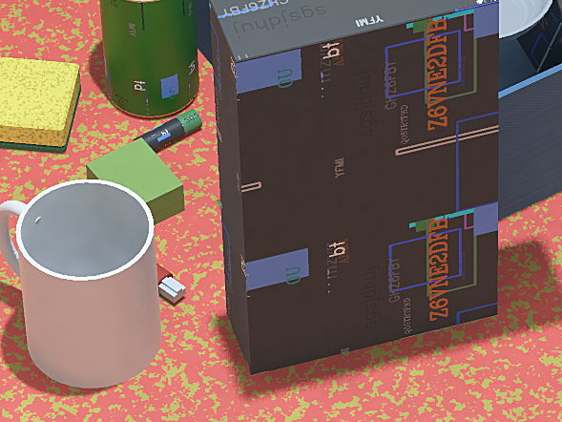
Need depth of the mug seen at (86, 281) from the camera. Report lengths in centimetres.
316 centimeters.

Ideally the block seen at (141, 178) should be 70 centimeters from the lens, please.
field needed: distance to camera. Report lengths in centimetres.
333 centimeters.

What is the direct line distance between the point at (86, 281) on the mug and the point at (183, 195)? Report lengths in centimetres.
19 centimeters.

